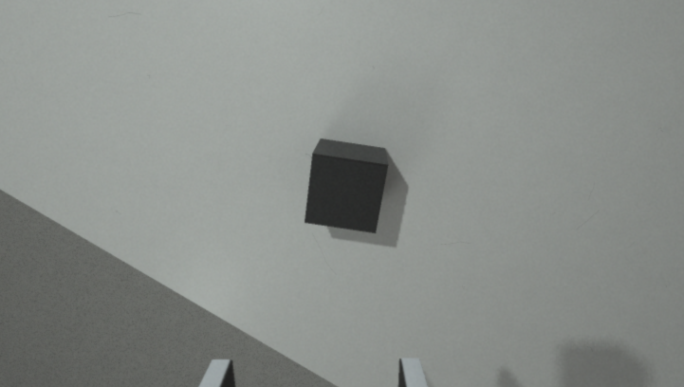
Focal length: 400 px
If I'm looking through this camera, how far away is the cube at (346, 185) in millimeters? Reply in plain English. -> 284 millimeters.
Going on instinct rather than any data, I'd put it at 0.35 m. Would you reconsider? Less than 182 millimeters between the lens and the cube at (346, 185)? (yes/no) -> no
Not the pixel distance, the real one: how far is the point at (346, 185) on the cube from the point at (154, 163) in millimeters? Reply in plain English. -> The distance is about 178 millimeters.
